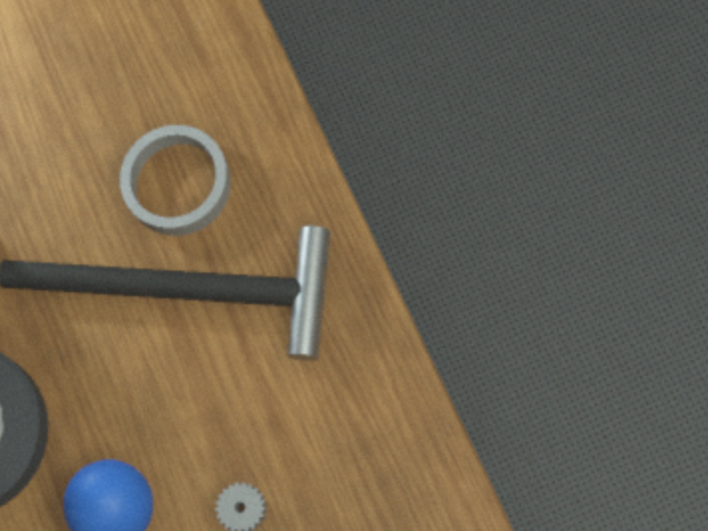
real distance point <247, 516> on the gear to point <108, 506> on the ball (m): 0.12
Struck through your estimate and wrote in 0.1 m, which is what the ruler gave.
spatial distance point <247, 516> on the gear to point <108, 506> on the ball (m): 0.1
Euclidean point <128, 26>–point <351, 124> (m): 0.63
